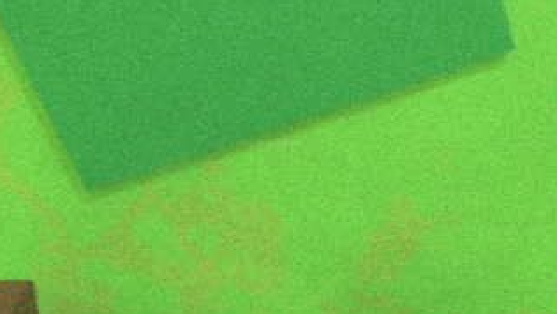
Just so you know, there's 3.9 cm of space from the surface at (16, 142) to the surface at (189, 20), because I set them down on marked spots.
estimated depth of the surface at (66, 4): 12.5 cm
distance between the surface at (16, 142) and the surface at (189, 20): 3.9 cm
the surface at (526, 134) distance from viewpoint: 14 cm
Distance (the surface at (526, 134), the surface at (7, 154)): 9.2 cm
